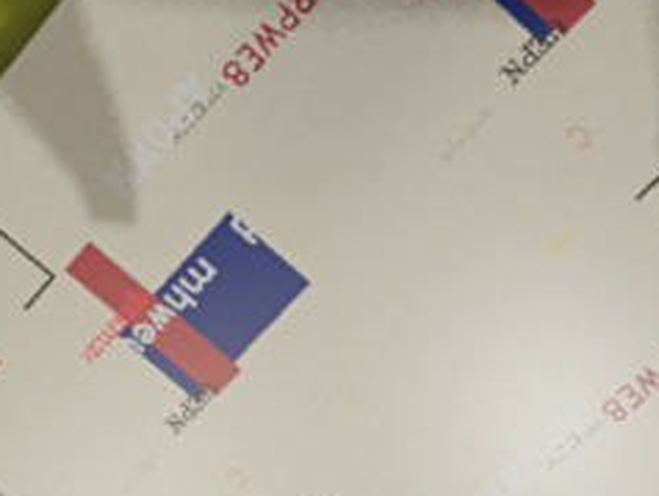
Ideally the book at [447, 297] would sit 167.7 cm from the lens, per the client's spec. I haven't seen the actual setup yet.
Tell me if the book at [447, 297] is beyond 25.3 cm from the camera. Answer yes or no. No.
